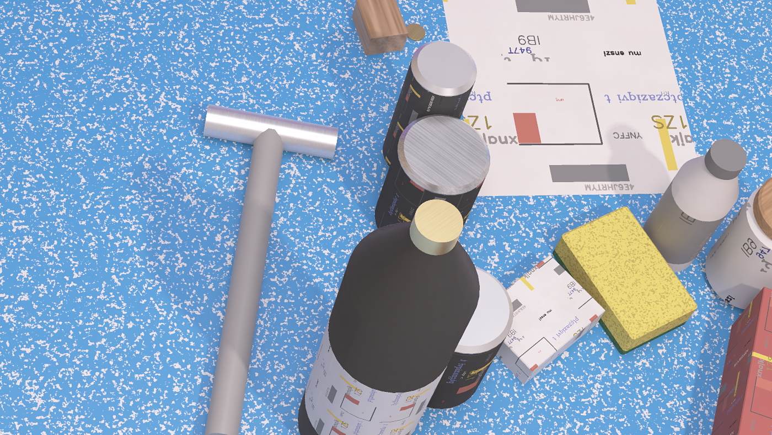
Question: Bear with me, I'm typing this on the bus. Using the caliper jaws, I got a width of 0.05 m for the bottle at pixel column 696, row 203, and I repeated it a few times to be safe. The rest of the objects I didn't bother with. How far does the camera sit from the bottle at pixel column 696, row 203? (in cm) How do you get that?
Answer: Physical size ~ 5.0 cm, as given
Opposite edges: (671, 182), (722, 219)
Size in the image = sqrt((722 - 671)**2 + (219 - 182)**2) = 63 px
Focal length ~ 1560 px
Distance from the camera = focal length * physical size / size in the image = 1560 * 5.0 / 63 = 123.8 cm
